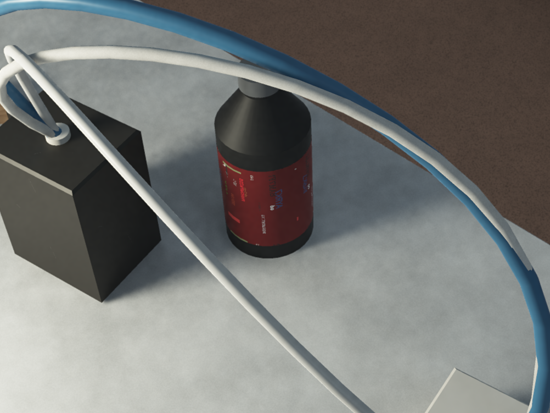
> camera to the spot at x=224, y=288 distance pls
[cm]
Roughly 78.9 cm
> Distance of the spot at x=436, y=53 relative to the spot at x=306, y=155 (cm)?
Roughly 121 cm
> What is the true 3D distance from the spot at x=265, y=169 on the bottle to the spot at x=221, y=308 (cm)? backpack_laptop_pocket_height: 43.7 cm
Roughly 11.5 cm
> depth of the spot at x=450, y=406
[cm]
Roughly 66.6 cm
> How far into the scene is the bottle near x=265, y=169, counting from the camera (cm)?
Roughly 73.3 cm
